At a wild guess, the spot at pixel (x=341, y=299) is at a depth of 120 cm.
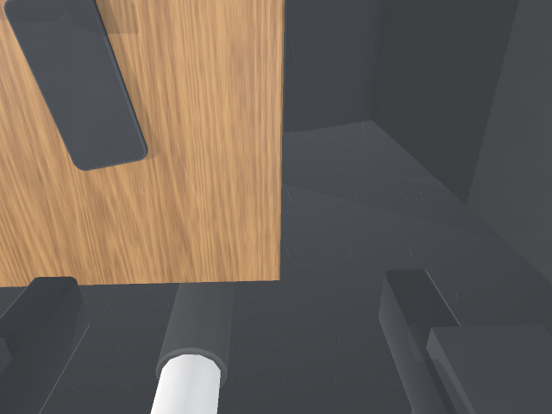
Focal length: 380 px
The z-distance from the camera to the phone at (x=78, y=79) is 33.2 cm.
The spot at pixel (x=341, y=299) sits 151.3 cm from the camera.
